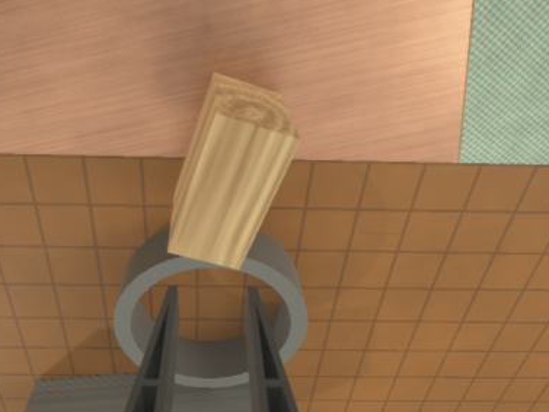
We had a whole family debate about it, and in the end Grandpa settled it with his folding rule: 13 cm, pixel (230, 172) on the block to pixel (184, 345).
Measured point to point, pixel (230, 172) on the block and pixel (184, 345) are 13 cm apart.
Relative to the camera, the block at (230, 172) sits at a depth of 13 cm.
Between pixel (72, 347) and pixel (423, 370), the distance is 20 cm.
